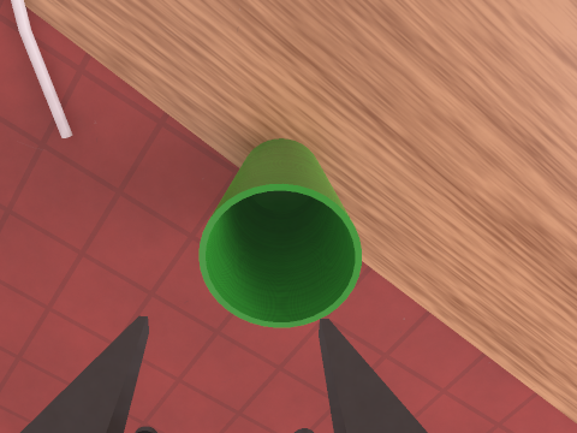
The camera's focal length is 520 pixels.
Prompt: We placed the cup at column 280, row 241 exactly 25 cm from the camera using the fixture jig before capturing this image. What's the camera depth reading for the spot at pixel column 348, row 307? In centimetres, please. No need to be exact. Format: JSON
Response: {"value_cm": 30}

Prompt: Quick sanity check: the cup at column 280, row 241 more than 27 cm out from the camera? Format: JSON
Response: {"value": false}

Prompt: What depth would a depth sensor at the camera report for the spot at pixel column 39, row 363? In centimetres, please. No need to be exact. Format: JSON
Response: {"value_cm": 32}

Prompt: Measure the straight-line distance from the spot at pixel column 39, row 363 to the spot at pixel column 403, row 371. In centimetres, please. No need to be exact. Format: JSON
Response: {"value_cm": 23}

